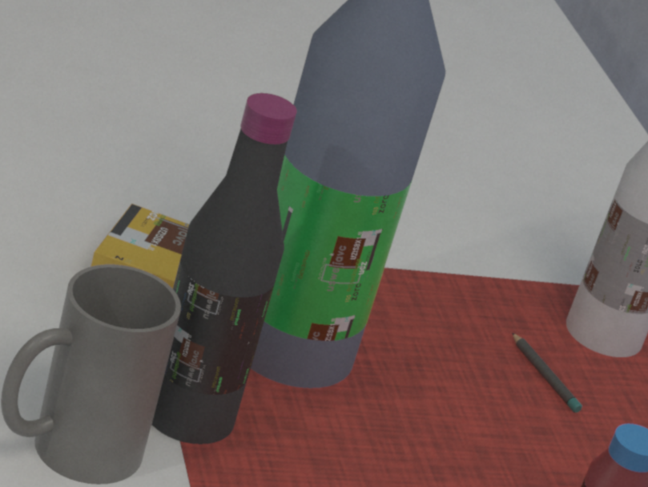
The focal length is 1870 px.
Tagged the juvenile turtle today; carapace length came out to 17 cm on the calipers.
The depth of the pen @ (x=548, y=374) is 134 cm.
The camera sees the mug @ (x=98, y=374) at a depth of 109 cm.
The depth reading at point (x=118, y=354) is 108 cm.
